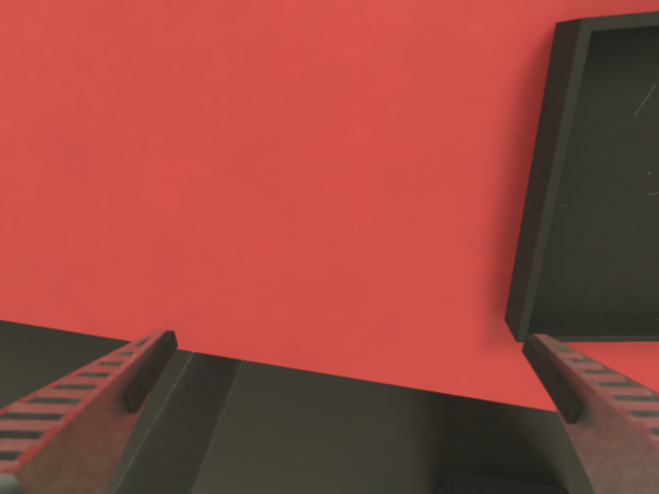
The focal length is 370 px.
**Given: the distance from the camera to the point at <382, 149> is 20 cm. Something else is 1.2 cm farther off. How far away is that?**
21.2 cm

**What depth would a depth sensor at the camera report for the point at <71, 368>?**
127.1 cm

